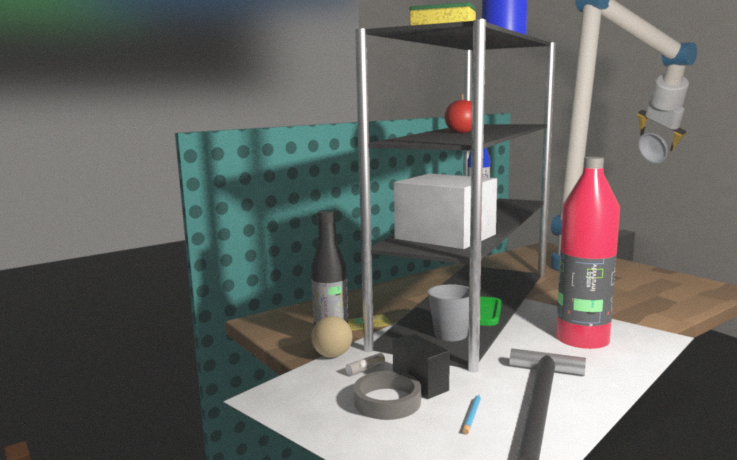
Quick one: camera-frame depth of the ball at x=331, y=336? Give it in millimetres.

944 mm.

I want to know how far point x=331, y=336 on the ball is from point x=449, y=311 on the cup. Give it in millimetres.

202 mm.

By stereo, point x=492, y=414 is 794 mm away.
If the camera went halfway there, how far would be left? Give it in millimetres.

397 mm.

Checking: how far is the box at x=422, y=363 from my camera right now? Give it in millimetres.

833 mm.

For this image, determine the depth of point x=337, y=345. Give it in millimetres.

947 mm.

